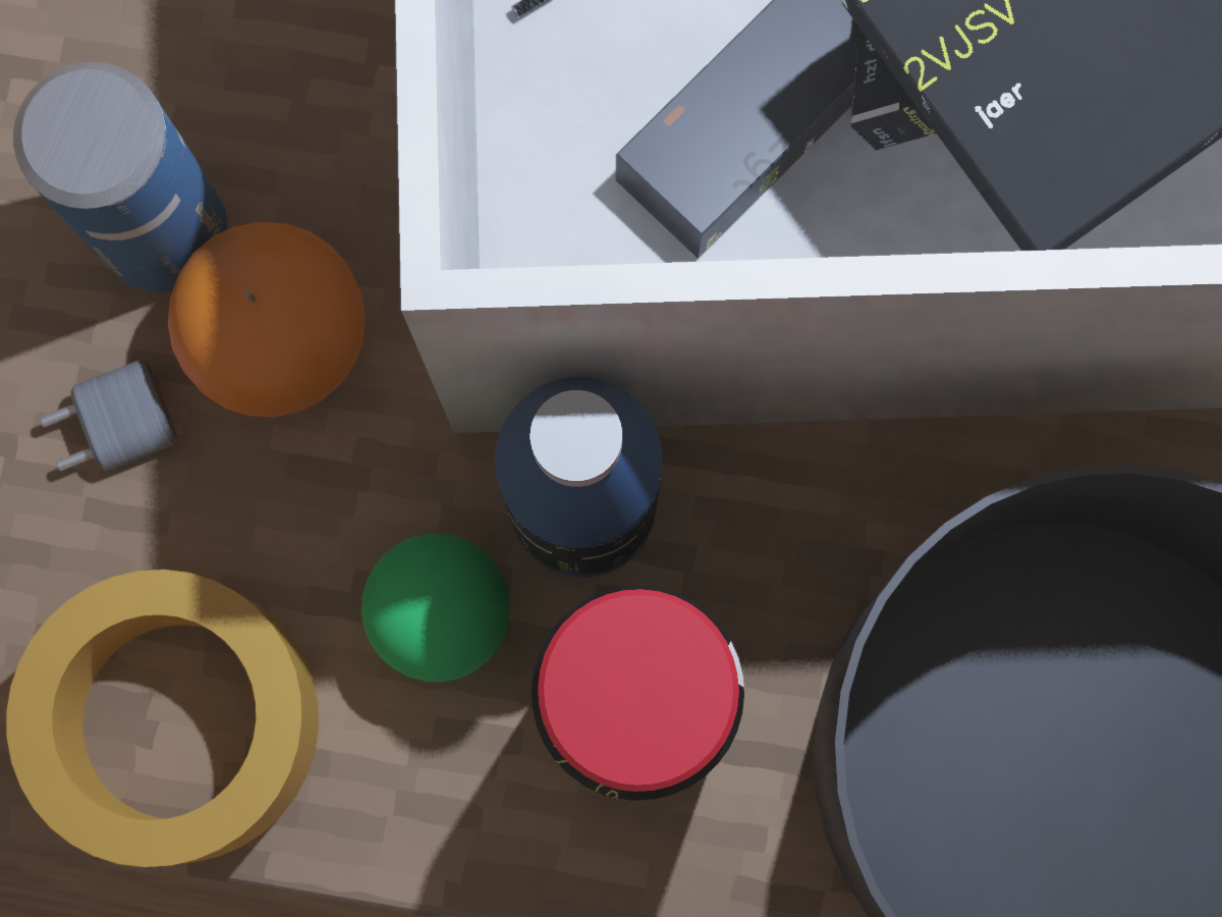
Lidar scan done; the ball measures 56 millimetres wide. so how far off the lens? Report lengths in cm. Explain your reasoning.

Real size ≈ 5.6 cm (your figure)
Edges: (362, 607), (509, 607)
Apparent size = 509 − 362 = 147 px
Focal length ≈ 2180 px
Distance from the camera = focal length × real size / apparent size = 2180 × 5.6 / 147 = 83.0 cm
